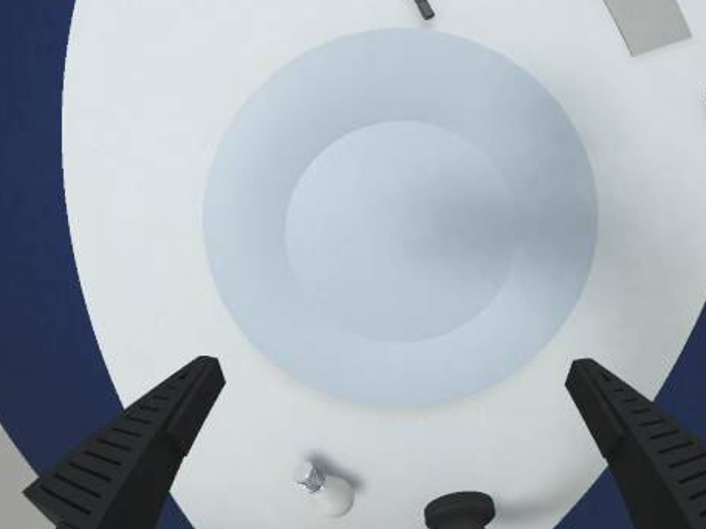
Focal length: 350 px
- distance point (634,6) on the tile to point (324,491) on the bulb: 49.3 cm
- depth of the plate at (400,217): 21.6 cm
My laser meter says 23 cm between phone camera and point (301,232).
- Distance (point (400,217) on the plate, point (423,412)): 17.7 cm
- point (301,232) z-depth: 23 cm
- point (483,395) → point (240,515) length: 40.9 cm
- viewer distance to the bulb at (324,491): 29.4 cm
